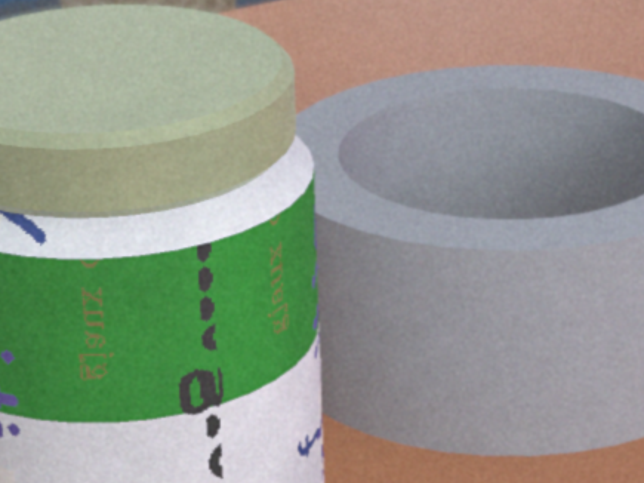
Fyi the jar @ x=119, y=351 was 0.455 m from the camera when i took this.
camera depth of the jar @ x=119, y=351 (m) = 0.455
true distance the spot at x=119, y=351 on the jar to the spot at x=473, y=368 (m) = 0.136
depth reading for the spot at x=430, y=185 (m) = 0.653
